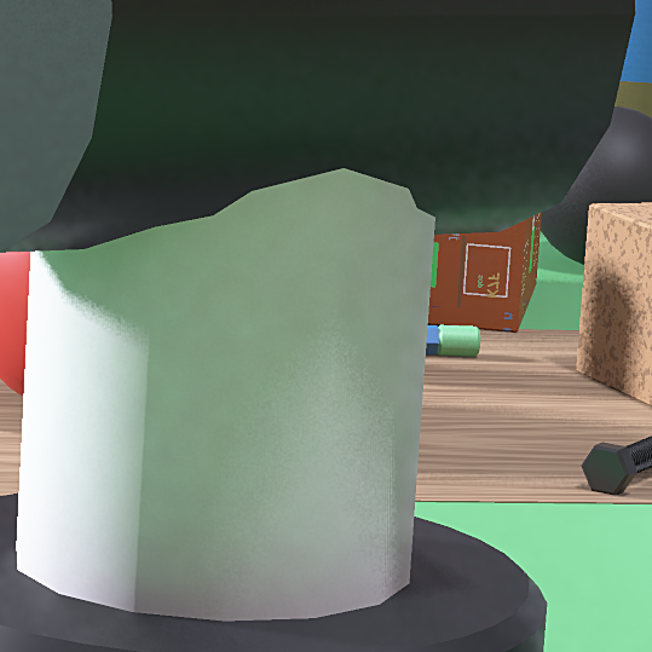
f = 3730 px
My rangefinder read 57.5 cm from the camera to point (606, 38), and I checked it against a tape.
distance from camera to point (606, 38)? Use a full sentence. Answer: The camera sees point (606, 38) at a depth of 57.5 cm.
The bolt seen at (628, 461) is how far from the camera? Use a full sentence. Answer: In camera coordinates, the bolt seen at (628, 461) has a depth of 78.2 cm.
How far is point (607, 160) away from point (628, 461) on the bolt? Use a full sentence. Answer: From point (628, 461) on the bolt to point (607, 160) it is 24.4 cm.
